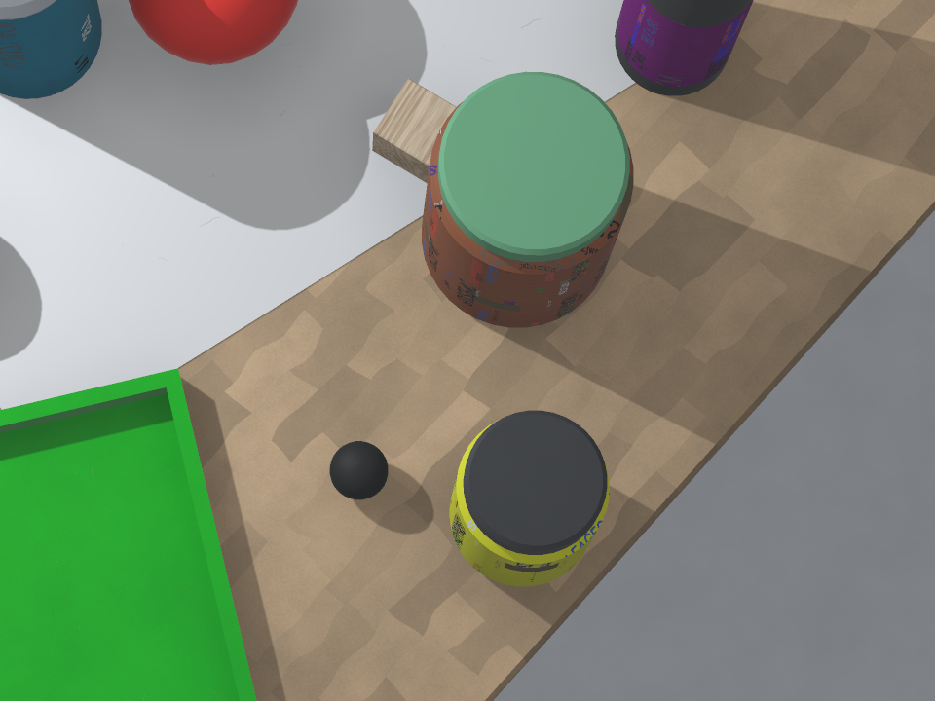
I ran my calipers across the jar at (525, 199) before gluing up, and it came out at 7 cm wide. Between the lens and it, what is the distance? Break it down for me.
Real size = 7.0 cm, as given
Opposite edges: (427, 183), (624, 216)
Size in pixels = √((624 − 427)² + (216 − 183)²) = 200 px
Focal length ≈ 3050 px
Depth = focal length × real size ÷ size in pixels = 3050 × 7.0 ÷ 200 = 106.8 cm
